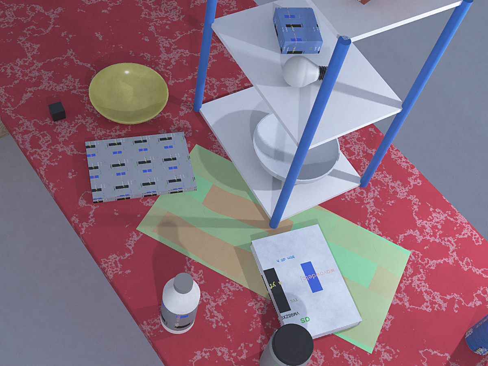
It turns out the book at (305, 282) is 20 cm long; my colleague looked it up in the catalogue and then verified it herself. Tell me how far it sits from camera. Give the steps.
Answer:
Physical span = 20.0 cm (given)
Endpoints: (286, 232), (326, 334)
Span in pixels = √((326 - 286)² + (334 - 232)²) = 110 px
Focal length ≈ 640 px
Distance from the camera = focal length × physical span / span in pixels = 640 × 20.0 / 110 = 116.4 cm
